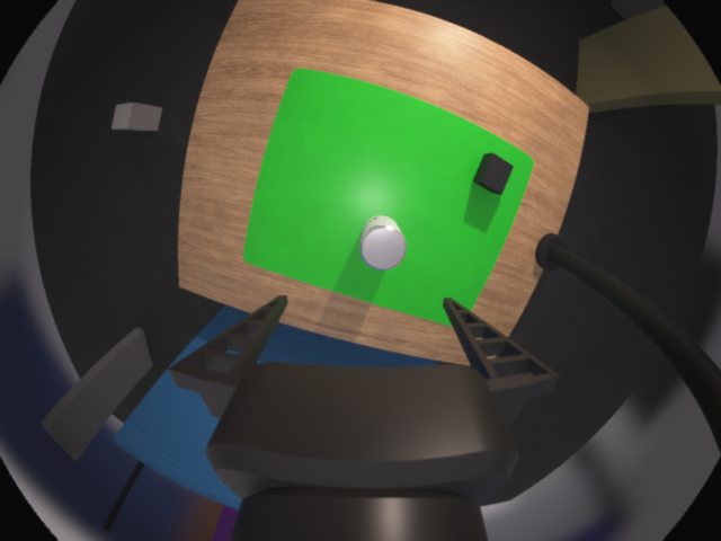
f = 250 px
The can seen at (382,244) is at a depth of 38.7 cm.
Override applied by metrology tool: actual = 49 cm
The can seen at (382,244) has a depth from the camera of 49 cm.
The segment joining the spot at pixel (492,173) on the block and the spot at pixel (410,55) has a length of 35.8 cm.
